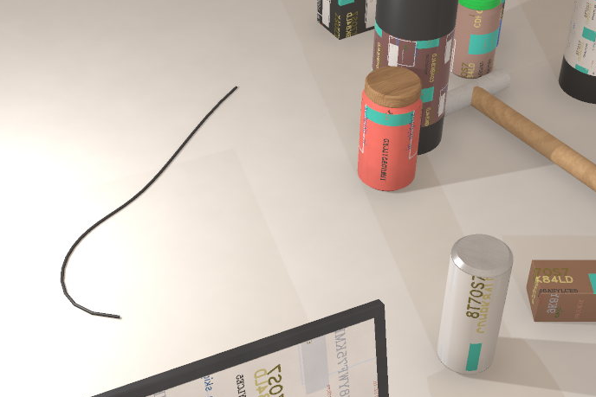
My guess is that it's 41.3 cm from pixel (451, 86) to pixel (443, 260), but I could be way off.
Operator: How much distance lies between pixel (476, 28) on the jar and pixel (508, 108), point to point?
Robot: 11.3 cm
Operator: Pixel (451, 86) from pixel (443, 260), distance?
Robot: 32.1 cm
